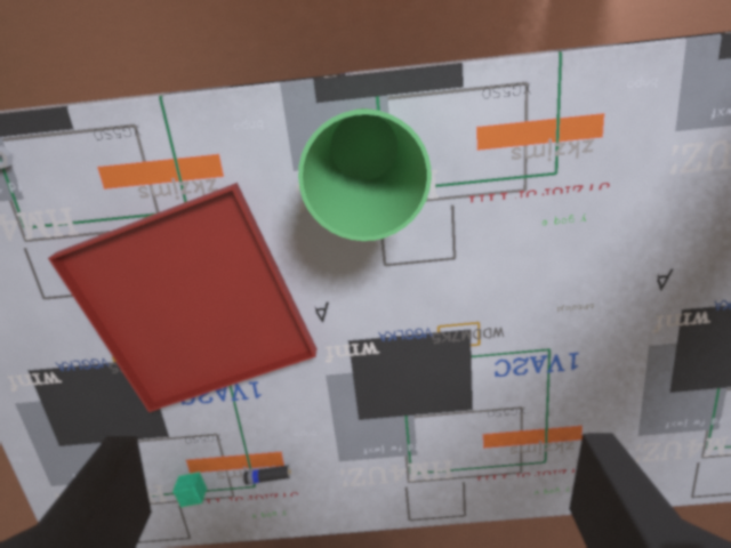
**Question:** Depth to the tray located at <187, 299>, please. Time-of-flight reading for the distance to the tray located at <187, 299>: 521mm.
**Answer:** 521mm

